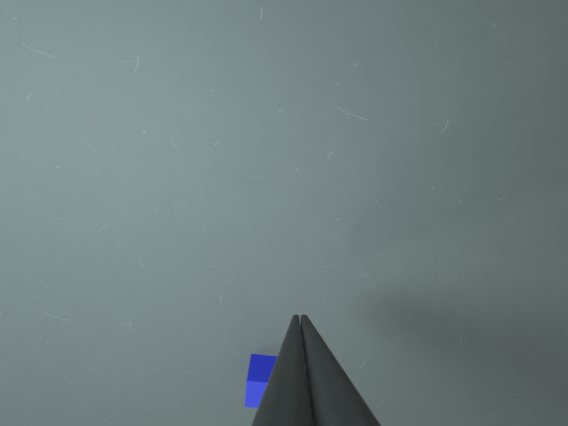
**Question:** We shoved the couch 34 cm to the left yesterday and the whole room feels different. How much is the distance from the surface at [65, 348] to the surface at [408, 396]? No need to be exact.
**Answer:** Looks like 26 cm.

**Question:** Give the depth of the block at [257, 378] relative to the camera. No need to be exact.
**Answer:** The depth is 20 cm.

